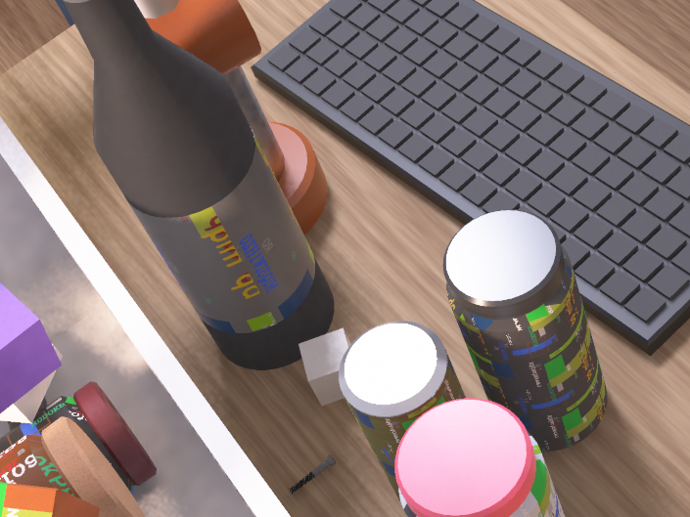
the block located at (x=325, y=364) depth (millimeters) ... 892
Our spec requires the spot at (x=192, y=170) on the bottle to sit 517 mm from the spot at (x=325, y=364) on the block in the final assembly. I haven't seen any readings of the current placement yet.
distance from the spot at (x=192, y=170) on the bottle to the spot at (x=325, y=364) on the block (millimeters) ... 156
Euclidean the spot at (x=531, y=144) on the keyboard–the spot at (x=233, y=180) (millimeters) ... 223
